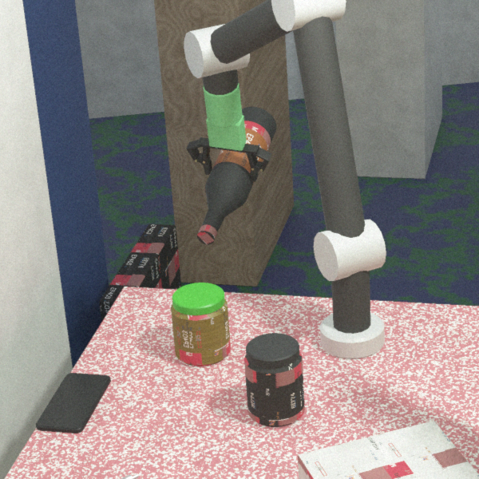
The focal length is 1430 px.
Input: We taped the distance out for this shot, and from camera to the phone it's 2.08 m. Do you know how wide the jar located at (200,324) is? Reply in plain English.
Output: 0.09 m wide.
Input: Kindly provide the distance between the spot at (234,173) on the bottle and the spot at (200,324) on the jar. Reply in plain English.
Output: Straight line: 0.4 m.
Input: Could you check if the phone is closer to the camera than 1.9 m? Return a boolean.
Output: False
